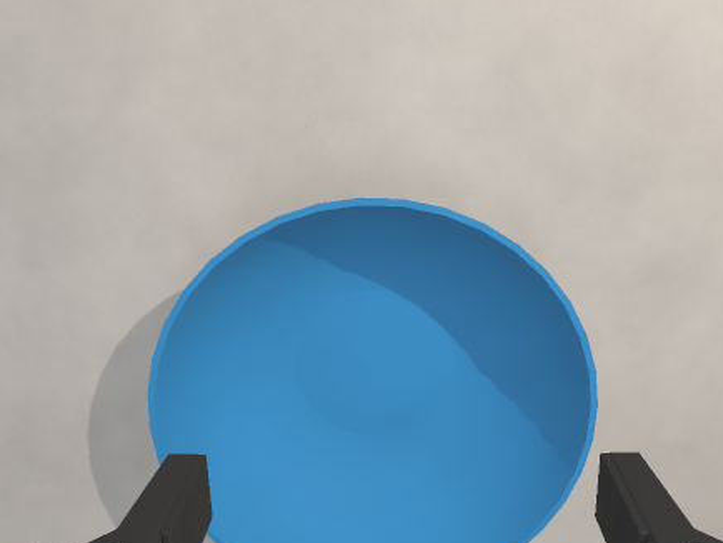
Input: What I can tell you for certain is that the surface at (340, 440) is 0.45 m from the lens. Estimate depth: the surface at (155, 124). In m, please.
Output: 0.394 m
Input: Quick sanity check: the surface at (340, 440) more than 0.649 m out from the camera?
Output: no
